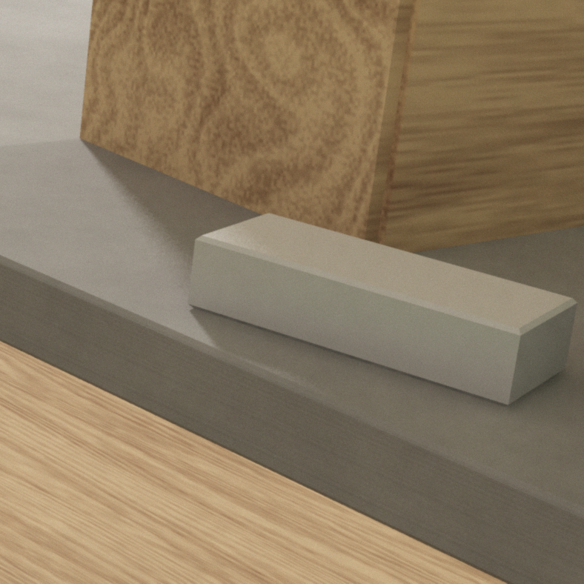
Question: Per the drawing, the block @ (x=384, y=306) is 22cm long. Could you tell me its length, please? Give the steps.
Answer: Actual size = 22.0 cm (from the question)
So the length is 22.0 cm.
